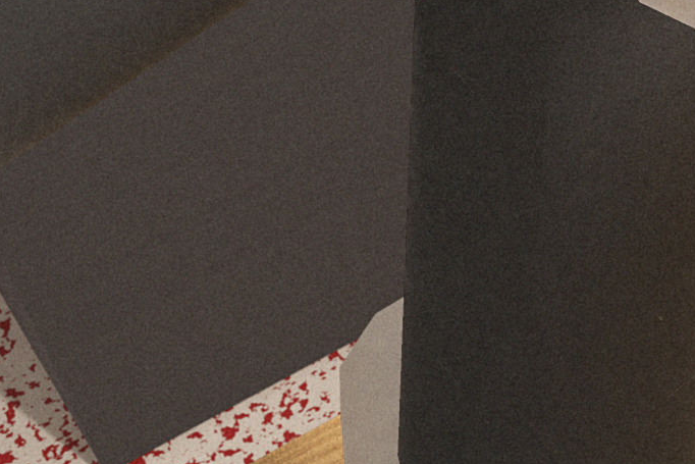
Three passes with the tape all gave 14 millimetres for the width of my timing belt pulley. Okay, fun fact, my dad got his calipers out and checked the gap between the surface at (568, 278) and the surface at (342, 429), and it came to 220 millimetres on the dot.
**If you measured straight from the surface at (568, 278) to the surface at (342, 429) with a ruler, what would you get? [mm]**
220 millimetres.

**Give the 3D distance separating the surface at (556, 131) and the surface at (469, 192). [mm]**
~44 millimetres.

